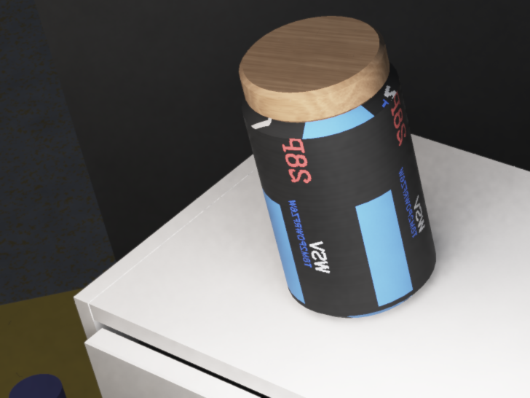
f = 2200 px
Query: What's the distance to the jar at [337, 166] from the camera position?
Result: Approx. 92.1cm.
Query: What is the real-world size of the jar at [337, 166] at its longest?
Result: Approx. 13.3cm.
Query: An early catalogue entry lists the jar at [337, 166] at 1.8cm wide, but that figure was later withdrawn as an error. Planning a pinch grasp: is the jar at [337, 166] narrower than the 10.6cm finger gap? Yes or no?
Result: Yes.
